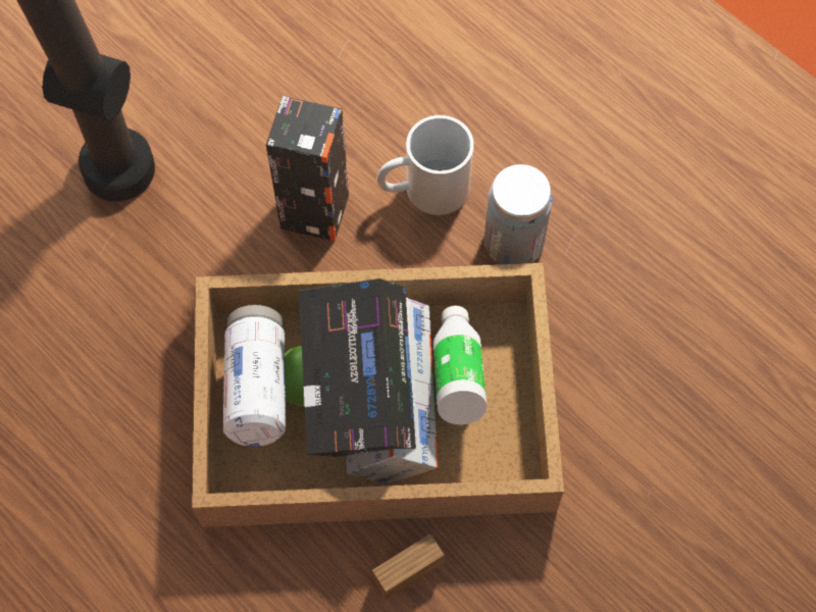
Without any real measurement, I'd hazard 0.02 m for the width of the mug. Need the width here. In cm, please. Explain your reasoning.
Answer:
Depth ~ 165.6 cm
Endpoints: (406, 147), (469, 181)
Size in pixels = sqrt((469 - 406)**2 + (181 - 147)**2) = 72 px
Focal length ~ 1450 px
Physical size = depth * size in pixels / focal length = 165.6 * 72 / 1450 = 8.2 cm
